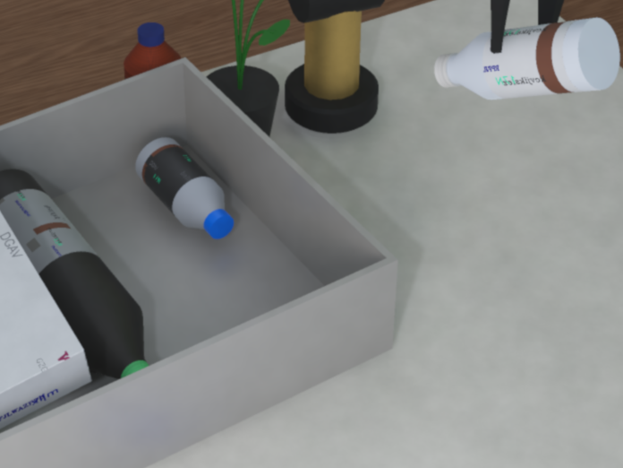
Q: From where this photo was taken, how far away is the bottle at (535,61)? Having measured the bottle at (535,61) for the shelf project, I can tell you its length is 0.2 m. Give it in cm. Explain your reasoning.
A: Physical size ~ 20.0 cm (as stated)
Endpoints: (435, 74), (618, 51)
Apparent size = sqrt((618 - 435)**2 + (74 - 51)**2) = 184 px
Focal length ~ 1570 px
Depth = focal length * physical size / apparent size = 1570 * 20.0 / 184 = 170.7 cm
